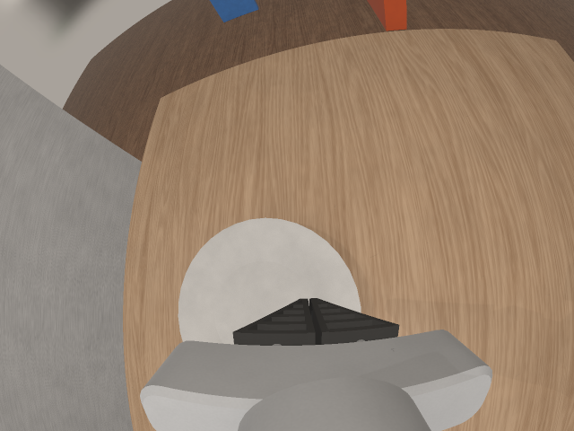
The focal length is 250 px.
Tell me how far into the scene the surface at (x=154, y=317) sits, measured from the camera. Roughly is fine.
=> 12 inches.
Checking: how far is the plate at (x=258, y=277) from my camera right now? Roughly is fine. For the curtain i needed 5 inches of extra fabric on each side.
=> 11 inches.
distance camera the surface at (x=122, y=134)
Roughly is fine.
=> 69 inches.
